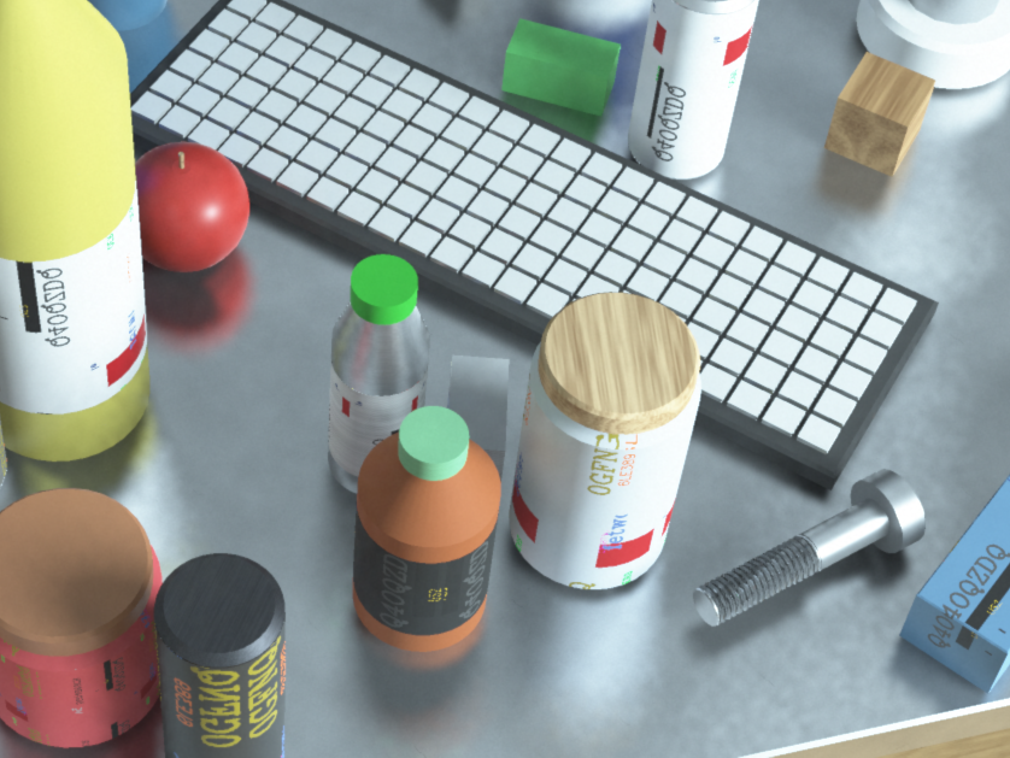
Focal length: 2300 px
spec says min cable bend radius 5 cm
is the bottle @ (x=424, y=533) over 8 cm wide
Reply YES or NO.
NO.
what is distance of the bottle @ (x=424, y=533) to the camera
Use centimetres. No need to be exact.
99 cm.
